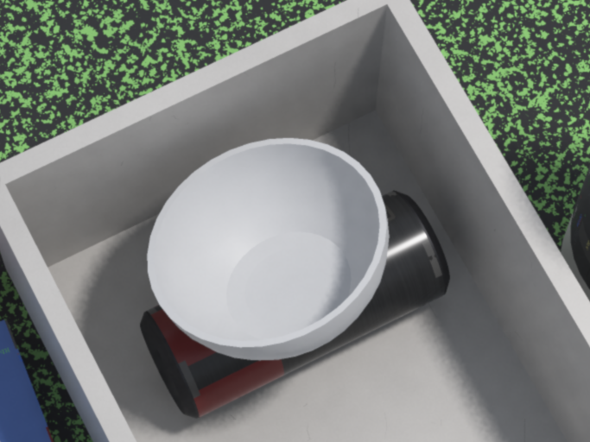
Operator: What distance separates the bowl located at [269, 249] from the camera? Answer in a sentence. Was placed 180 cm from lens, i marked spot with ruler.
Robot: Relative to the camera, the bowl located at [269, 249] sits at a depth of 180 cm.
